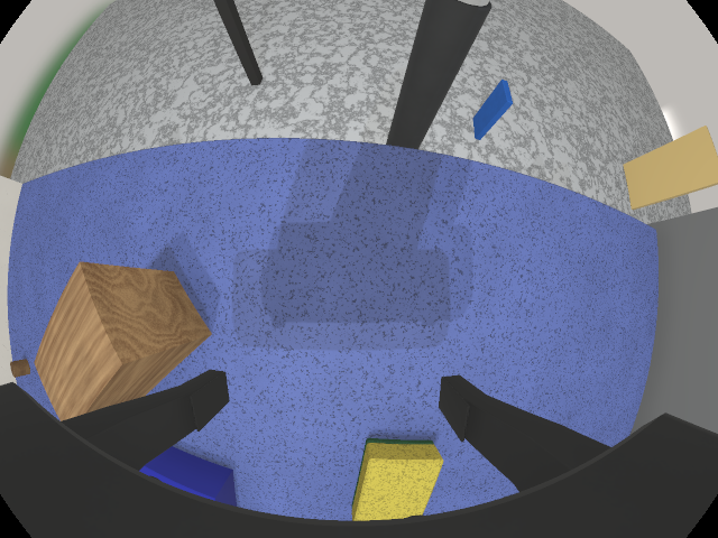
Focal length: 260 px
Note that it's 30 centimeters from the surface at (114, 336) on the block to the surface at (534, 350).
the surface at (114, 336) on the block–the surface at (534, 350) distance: 30 centimeters
